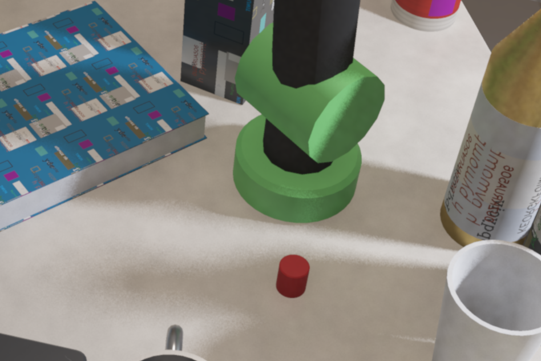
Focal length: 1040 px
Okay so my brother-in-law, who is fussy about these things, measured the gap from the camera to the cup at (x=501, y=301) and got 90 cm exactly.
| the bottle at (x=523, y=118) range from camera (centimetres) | 90 |
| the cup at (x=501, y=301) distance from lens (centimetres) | 90 |
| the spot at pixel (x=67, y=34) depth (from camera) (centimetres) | 114 |
